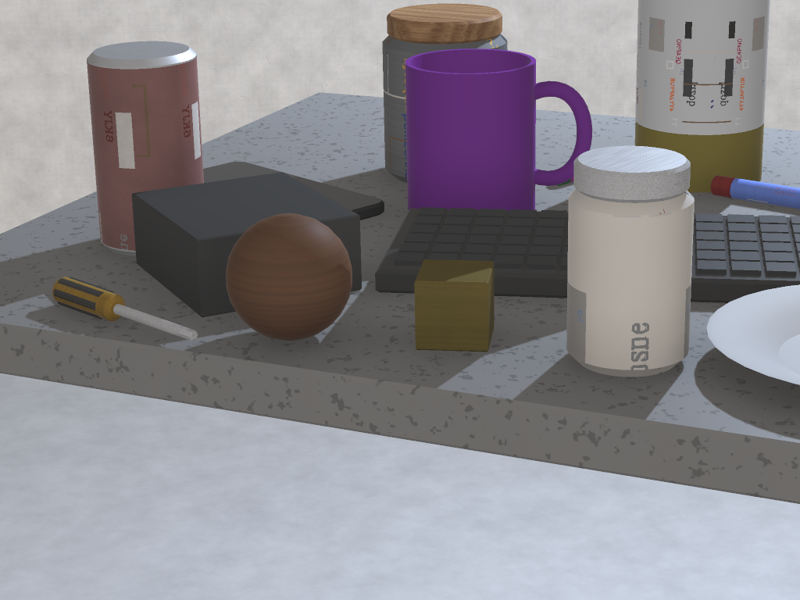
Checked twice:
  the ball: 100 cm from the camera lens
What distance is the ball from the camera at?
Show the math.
Depth: about 100.0 cm (your figure)
So the depth is 100.0 cm.
